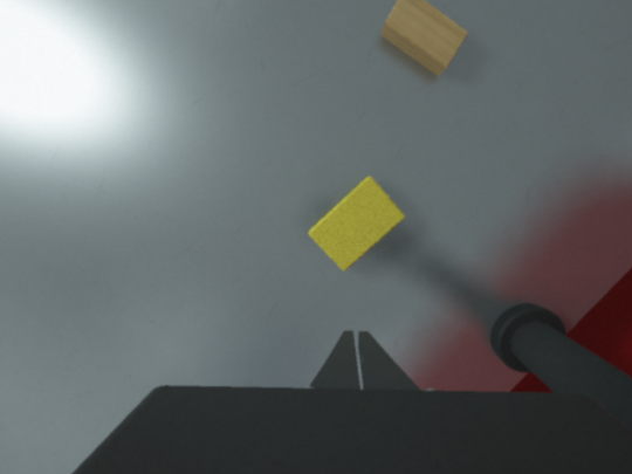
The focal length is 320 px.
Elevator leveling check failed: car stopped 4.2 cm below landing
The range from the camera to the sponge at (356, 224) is 36 cm.
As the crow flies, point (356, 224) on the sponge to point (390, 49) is 19.7 cm.
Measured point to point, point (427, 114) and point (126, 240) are 39 cm apart.
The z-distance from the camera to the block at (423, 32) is 33 cm.
